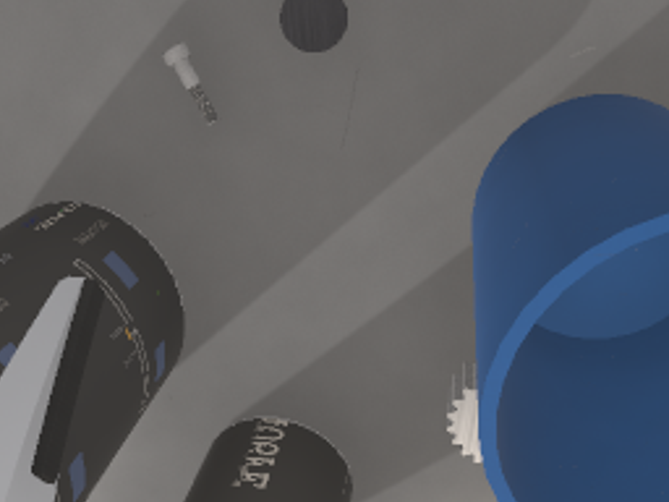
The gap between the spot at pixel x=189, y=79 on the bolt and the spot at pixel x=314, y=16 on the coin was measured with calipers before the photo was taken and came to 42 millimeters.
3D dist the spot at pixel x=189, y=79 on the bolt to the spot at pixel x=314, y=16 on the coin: 42 millimeters
